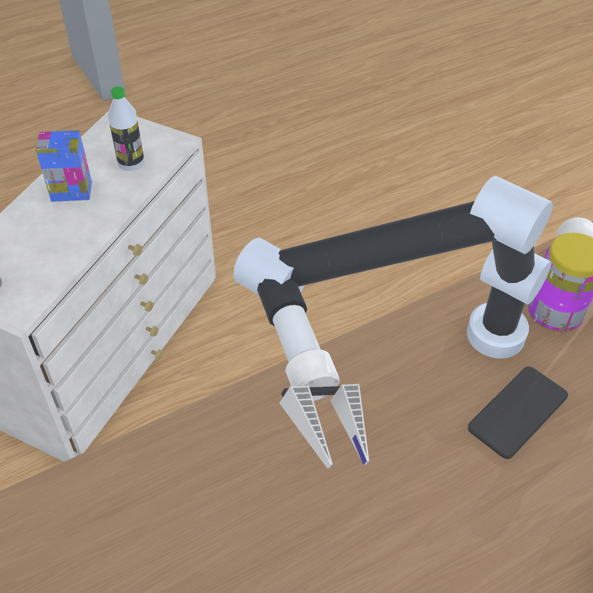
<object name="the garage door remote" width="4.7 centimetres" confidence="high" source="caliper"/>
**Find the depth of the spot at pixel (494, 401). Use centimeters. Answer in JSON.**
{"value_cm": 116.1}

